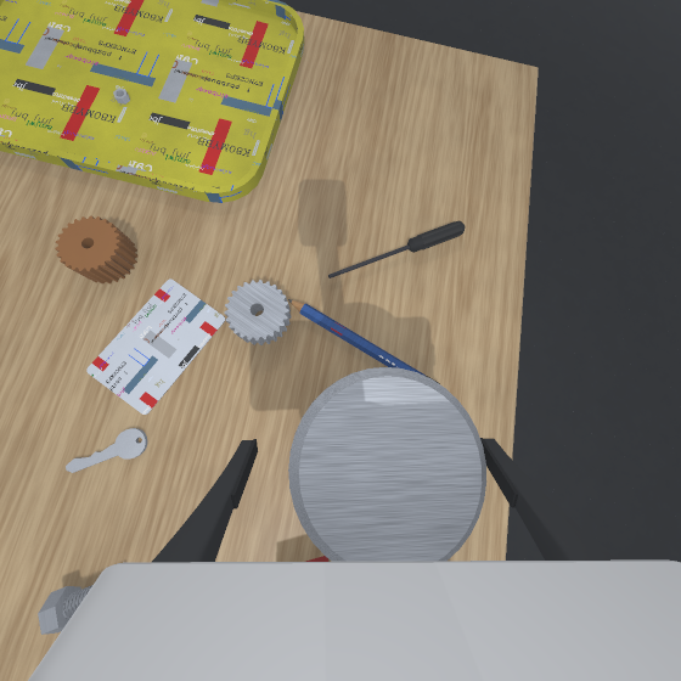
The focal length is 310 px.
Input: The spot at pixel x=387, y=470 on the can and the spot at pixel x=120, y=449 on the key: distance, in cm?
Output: 18.8 cm.
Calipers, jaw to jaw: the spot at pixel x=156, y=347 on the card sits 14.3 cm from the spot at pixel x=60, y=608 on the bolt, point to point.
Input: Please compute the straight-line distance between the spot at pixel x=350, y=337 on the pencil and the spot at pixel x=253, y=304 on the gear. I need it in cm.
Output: 6.7 cm.
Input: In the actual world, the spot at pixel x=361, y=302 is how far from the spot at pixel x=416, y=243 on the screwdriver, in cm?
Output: 5.8 cm.
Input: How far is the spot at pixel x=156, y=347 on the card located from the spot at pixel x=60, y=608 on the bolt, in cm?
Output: 14.3 cm.
